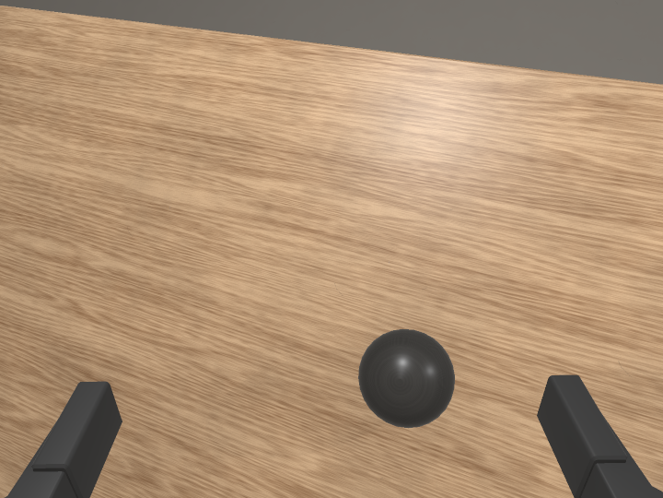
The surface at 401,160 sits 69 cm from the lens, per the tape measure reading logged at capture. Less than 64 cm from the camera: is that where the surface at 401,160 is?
no

